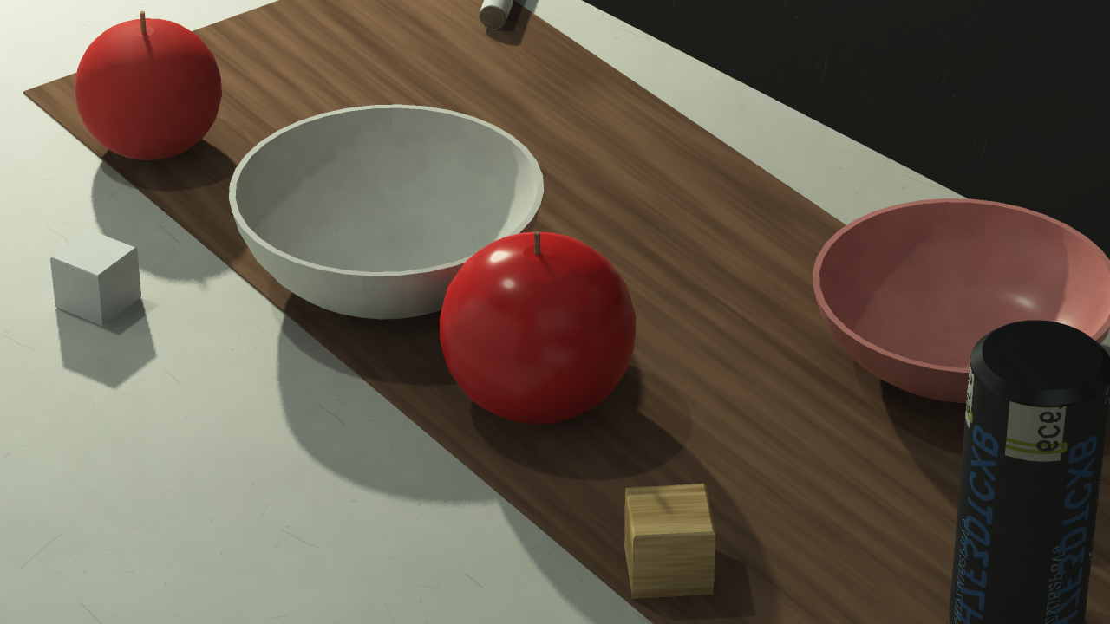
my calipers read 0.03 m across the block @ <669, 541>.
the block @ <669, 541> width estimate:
0.03 m
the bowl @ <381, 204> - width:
0.11 m
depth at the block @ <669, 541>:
1.13 m
